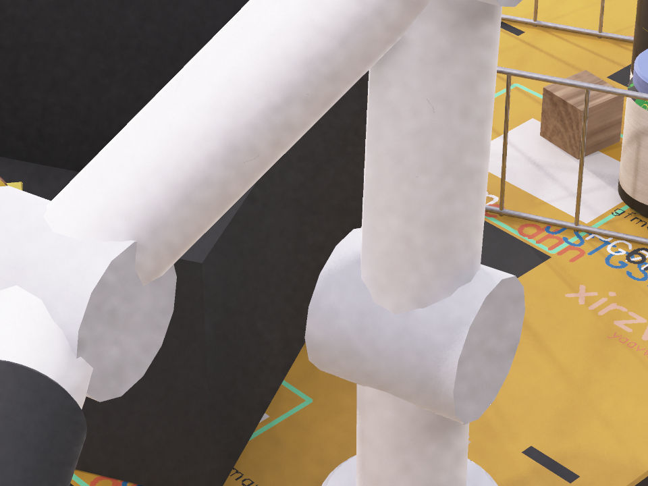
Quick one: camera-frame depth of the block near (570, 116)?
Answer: The camera is 144.2 centimeters from the block near (570, 116).
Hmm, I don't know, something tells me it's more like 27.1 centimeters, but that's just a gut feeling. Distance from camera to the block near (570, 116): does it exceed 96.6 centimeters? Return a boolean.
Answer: True
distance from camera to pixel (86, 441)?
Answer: I'd estimate 116.2 centimeters.
